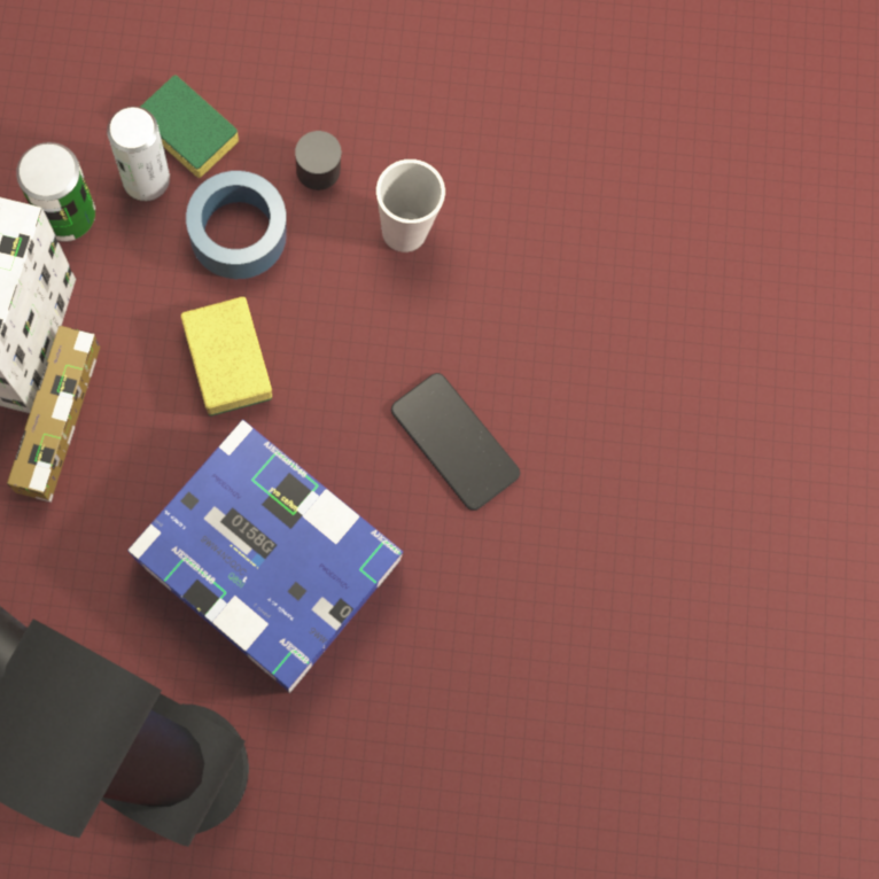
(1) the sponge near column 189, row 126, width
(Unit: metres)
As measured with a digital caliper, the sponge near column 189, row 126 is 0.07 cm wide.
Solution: I think there's been a mix-up: it looks like 0.07 m, not 0.07 cm.
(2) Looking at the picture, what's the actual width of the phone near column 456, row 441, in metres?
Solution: Roughly 0.07 m.
